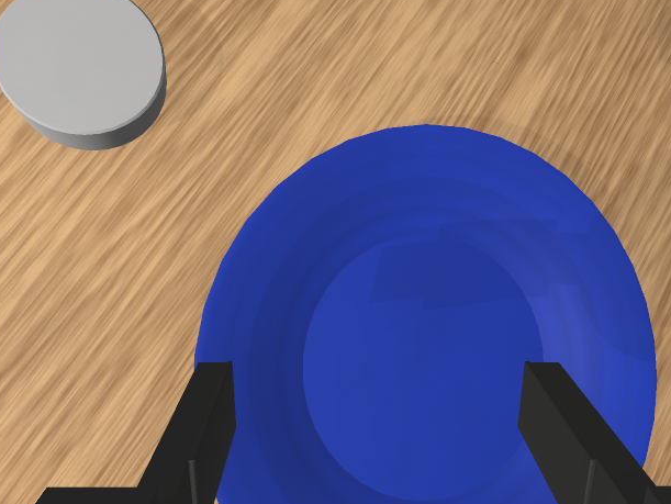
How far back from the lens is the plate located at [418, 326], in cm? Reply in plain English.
21.8 cm.
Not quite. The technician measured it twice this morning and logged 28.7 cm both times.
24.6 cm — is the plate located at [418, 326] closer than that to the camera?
no
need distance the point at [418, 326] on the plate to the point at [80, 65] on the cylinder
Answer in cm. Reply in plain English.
It comes to 19.9 cm.
